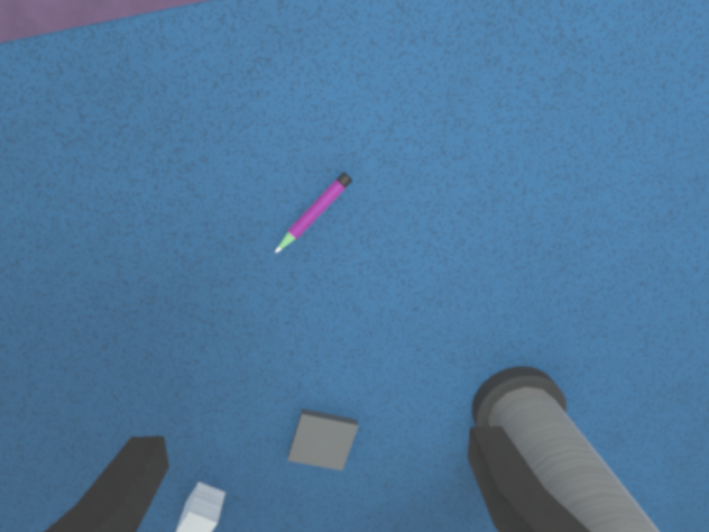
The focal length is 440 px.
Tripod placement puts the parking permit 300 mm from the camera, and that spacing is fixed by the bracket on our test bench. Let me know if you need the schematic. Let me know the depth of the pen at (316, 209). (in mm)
Roughly 356 mm.
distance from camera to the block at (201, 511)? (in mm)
It's roughly 425 mm from the lens.
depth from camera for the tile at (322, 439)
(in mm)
Looks like 434 mm.
